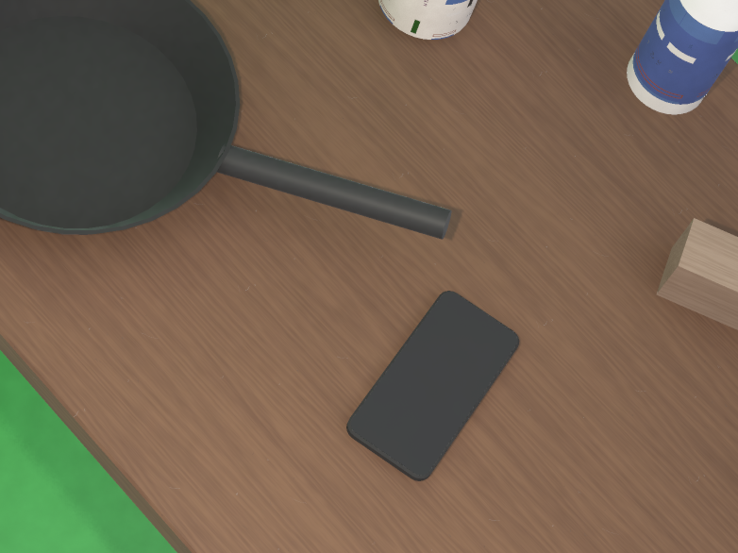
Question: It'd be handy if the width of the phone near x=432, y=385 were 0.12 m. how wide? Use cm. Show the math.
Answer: Depth ≈ 122.8 cm
Opposite edges: (393, 357), (472, 412)
Apparent span = sqrt((472 - 393)^2 + (412 - 357)^2) = 96 px
Focal length ≈ 1720 px
True span = depth * apparent span / focal length = 122.8 * 96 / 1720 = 6.9 cm
